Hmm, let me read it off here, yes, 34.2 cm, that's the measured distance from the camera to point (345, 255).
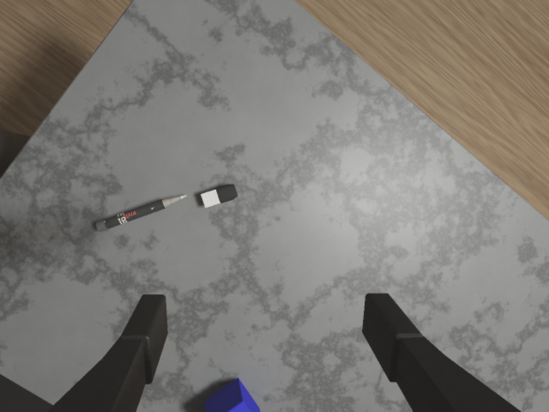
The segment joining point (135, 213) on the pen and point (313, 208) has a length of 15.6 cm.
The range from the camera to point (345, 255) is 34.2 cm.
